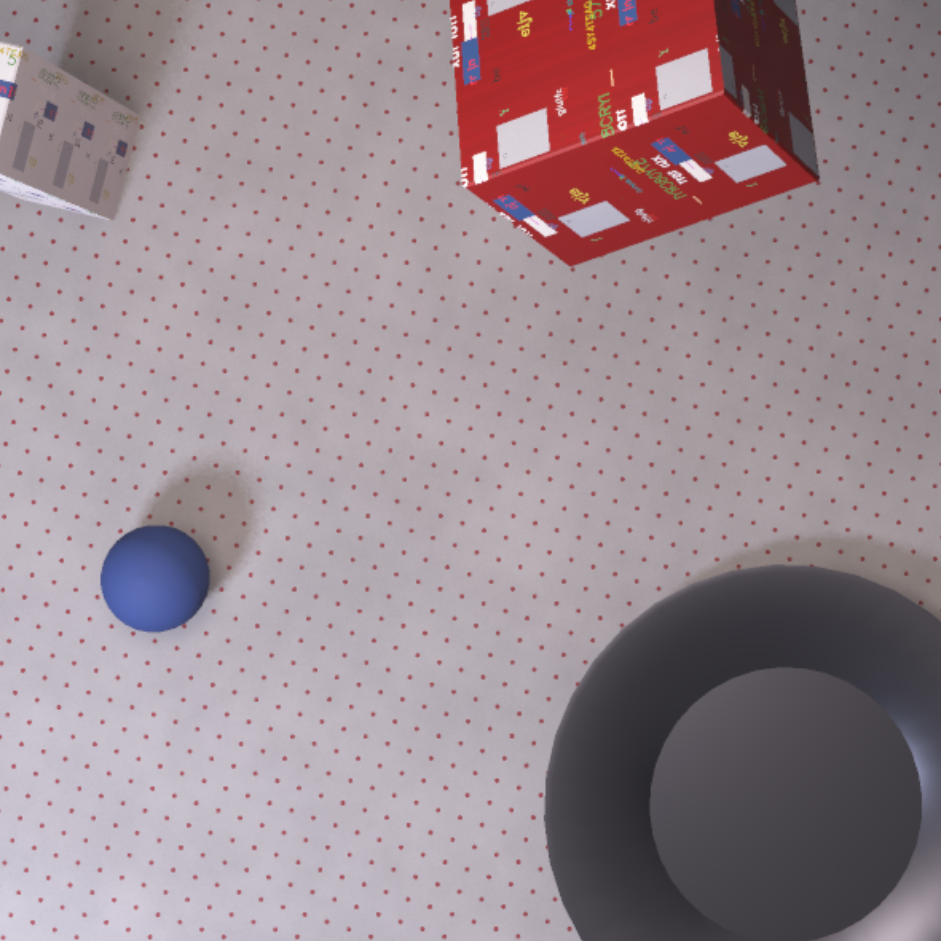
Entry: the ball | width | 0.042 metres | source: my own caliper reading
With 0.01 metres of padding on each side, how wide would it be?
0.062 metres
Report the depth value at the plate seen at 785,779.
1.181 metres
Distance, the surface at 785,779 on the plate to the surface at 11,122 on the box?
0.404 metres
